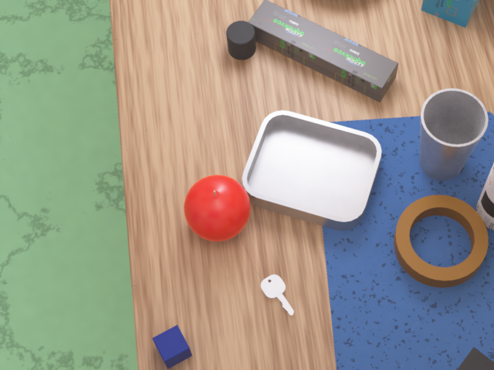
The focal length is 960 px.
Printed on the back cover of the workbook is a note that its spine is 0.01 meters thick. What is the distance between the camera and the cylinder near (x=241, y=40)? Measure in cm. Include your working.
Real span ≈ 3.7 cm
Edges: (226, 41), (255, 39)
Span in pixels = √((255 - 226)² + (41 - 39)²) = 29 px
Distance = focal length · real span / span in pixels = 960 · 3.7 / 29 = 122.5 cm
